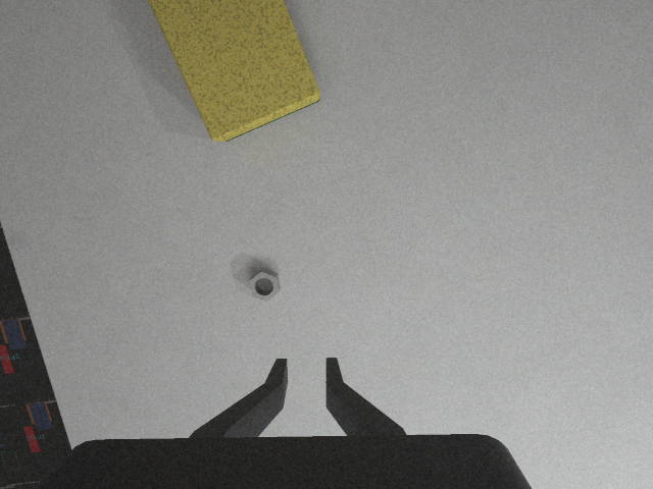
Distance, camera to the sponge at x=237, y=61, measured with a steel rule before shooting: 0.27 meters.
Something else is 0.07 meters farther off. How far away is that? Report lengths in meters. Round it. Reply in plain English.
That comes to 0.34 meters.
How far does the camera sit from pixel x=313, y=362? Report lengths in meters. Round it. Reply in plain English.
That's 0.34 meters.
